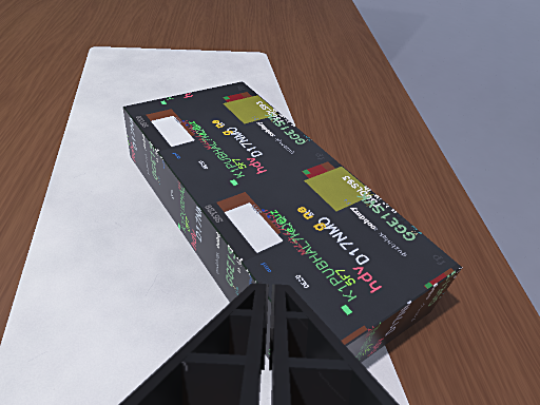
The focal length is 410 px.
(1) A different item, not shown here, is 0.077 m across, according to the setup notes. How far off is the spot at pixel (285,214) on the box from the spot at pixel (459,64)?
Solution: 2.289 m
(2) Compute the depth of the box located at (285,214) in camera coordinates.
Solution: 0.255 m
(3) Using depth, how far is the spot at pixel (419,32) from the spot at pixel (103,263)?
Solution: 2.657 m
